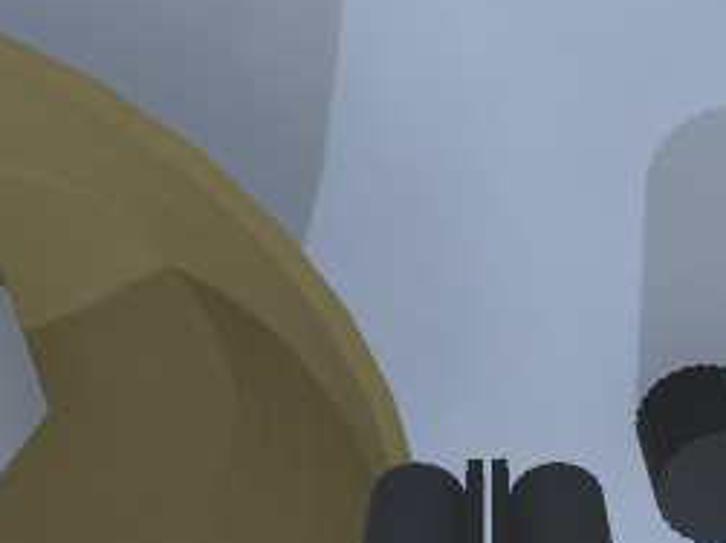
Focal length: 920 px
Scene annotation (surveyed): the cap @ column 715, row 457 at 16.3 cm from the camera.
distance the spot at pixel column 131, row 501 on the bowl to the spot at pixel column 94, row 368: 3.3 cm.
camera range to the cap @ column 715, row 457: 16.3 cm.
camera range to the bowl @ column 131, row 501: 20.4 cm.
